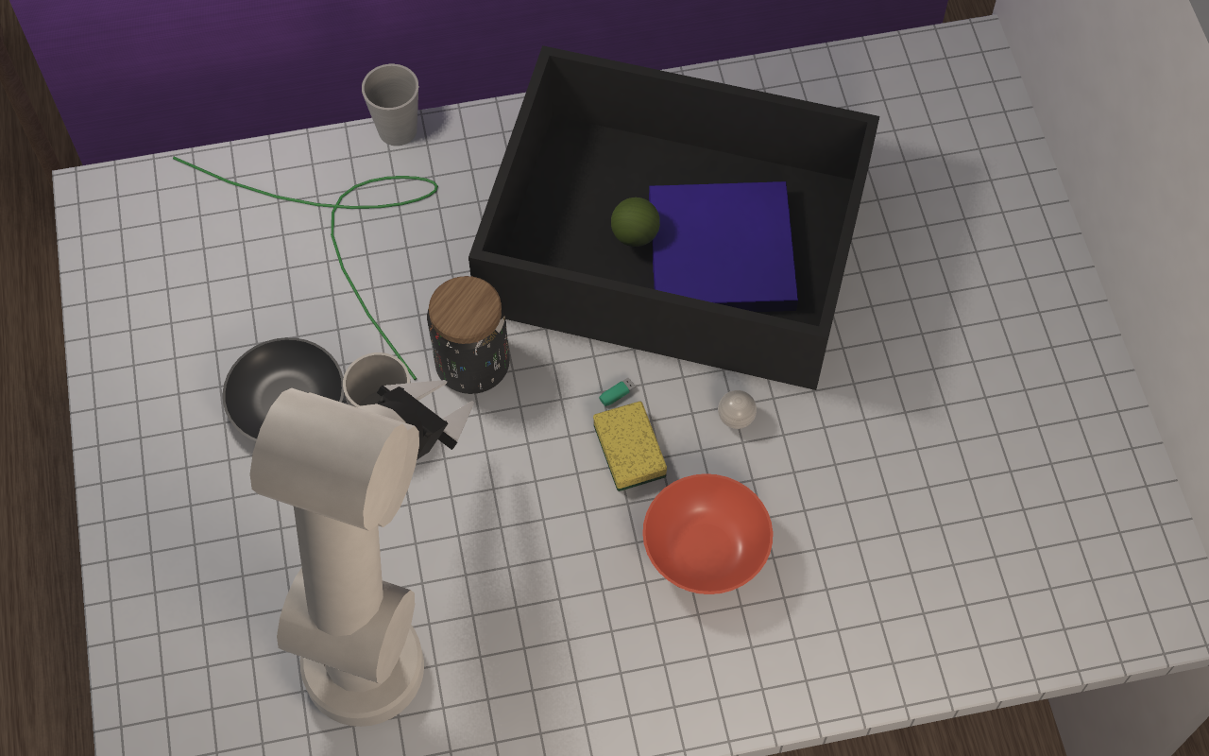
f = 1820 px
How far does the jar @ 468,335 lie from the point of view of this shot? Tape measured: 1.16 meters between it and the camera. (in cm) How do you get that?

Distance from the camera ≈ 116.0 cm (from the question)
So the depth is 116.0 cm.
